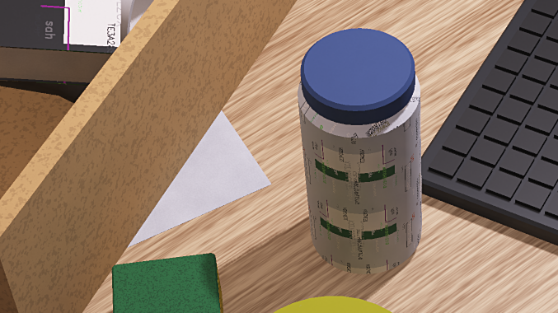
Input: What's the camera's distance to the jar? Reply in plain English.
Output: Maybe 82.9 cm.
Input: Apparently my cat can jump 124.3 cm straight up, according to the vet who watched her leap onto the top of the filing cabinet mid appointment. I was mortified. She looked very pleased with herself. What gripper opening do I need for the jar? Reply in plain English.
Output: roughly 6.4 cm
